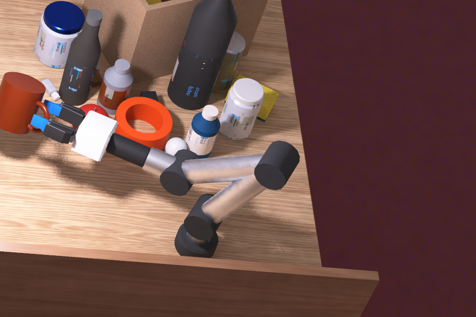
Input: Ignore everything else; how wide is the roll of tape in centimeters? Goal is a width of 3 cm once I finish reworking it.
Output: I'd estimate 11 cm.
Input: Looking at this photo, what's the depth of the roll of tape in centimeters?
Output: About 345 cm from the camera.
